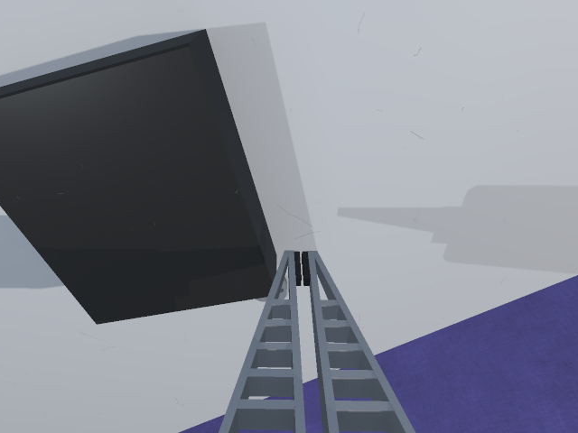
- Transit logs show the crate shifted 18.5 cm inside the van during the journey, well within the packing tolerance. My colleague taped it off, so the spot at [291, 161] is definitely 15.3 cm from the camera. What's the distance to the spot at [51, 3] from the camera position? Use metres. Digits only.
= 0.116
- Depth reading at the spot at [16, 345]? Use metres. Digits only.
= 0.221
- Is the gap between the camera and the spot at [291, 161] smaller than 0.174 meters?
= yep
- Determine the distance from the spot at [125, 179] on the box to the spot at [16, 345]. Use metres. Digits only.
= 0.182
